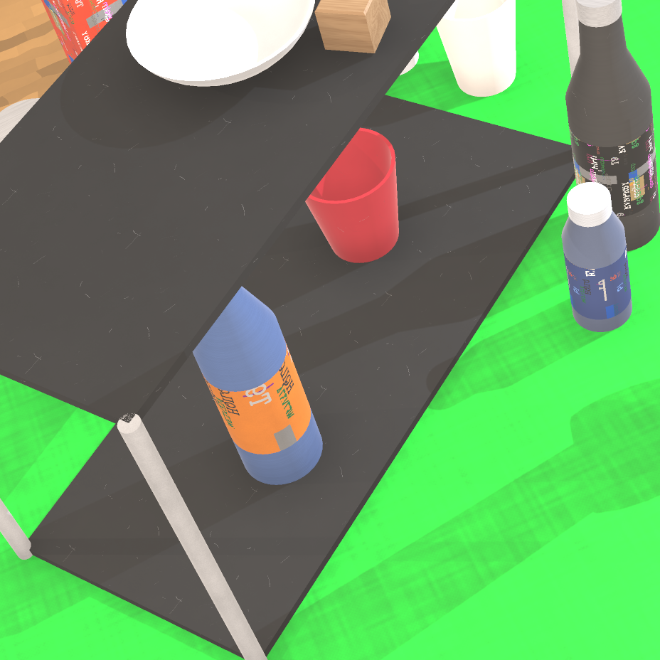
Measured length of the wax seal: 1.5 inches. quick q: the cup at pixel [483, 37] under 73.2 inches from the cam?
yes
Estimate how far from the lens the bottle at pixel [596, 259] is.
43.5 inches
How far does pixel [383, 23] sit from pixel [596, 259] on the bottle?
9.5 inches
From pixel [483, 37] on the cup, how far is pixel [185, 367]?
14.2 inches
